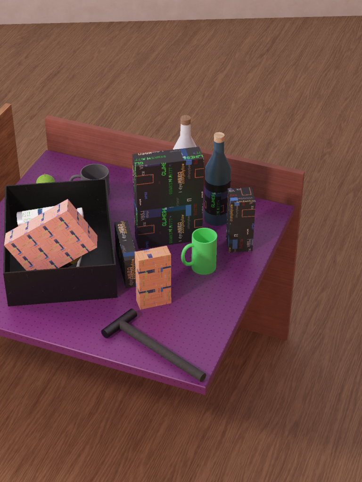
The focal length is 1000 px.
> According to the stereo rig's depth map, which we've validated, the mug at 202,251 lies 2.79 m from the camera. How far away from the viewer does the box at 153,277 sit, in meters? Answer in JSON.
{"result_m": 2.67}
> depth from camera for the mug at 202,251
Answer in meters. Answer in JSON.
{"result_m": 2.79}
